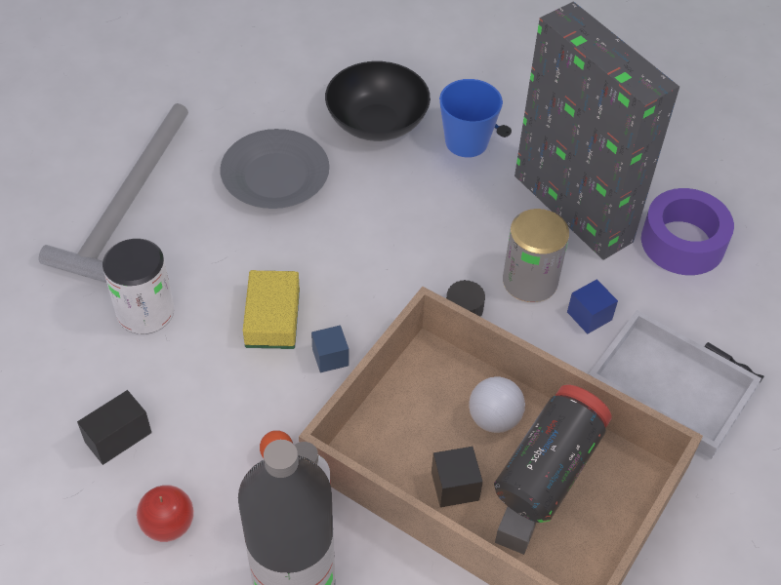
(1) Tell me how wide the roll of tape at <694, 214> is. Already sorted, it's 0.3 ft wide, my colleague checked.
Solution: Width-wise, the roll of tape at <694, 214> comes in at 0.3 ft.
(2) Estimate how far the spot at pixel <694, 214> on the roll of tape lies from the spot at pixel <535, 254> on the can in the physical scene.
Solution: A string stretched from the spot at pixel <535, 254> on the can to the spot at pixel <694, 214> on the roll of tape would measure 0.8 ft.
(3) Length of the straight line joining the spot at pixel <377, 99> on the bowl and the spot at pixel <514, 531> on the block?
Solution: Taking depth into account, the spot at pixel <377, 99> on the bowl and the spot at pixel <514, 531> on the block are 2 ft apart.
